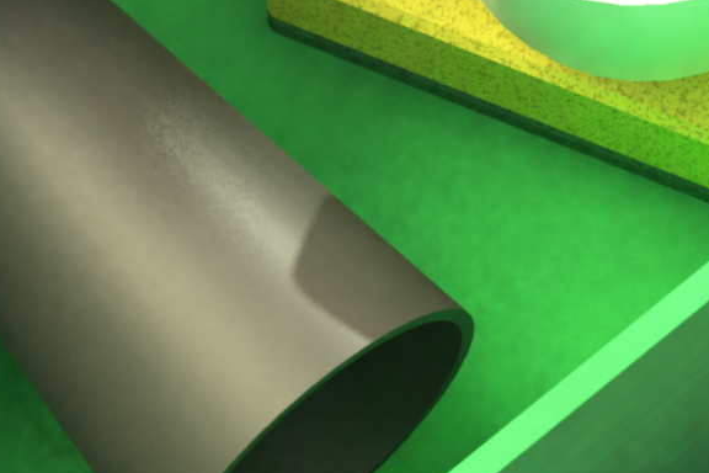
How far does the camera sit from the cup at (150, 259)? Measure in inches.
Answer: Approximately 26.7 inches
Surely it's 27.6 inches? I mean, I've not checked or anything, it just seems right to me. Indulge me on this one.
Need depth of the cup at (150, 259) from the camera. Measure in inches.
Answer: Approximately 26.7 inches
